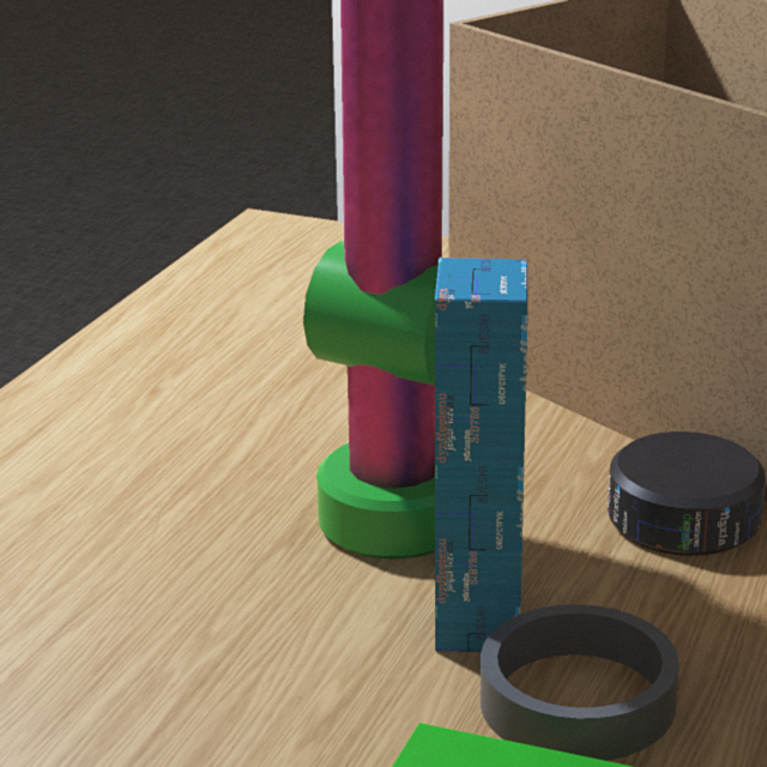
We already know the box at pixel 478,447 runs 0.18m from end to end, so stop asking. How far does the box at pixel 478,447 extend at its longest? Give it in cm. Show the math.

True span ≈ 18.0 cm (given)
No estimate is needed, so the answer is 18.0 cm.
